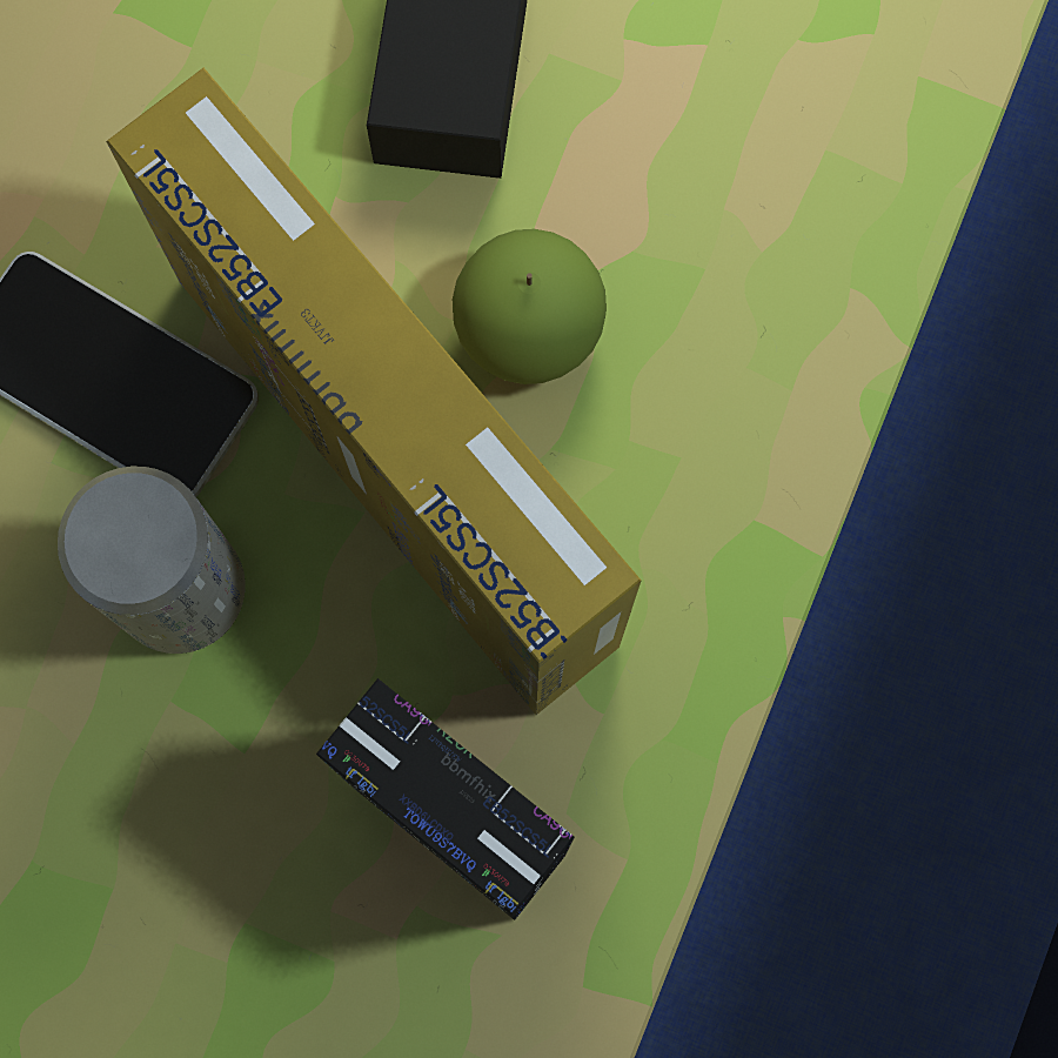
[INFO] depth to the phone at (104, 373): 0.957 m.
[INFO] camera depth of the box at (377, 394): 0.77 m.
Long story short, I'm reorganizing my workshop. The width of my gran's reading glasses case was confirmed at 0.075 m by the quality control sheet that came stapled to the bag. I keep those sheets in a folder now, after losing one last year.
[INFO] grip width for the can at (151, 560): 0.063 m.
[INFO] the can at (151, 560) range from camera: 0.818 m.
